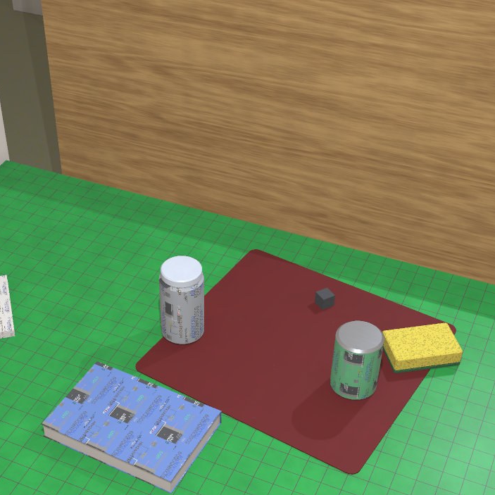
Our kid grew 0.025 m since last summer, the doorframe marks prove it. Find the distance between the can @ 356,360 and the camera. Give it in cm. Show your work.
Physical size ≈ 7.2 cm
Edge pixels: (333, 356), (380, 364)
Size in pixels = √((380 - 333)² + (364 - 356)²) = 48 px
Focal length ≈ 950 px
Depth = focal length · physical size / size in pixels = 950 · 7.2 / 48 = 142.5 cm
